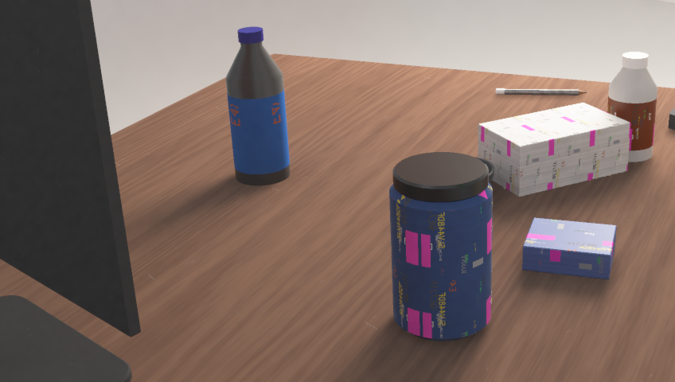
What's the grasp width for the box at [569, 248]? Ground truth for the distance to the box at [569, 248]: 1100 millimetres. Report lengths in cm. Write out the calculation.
Distance from the camera ≈ 110.0 cm (as stated)
Opposite edges: (525, 242), (613, 252)
Span in the image = √((613 - 525)² + (252 - 242)²) = 89 px
Focal length ≈ 960 px
True span = distance from the camera · span in the image / focal length = 110.0 · 89 / 960 = 10.2 cm
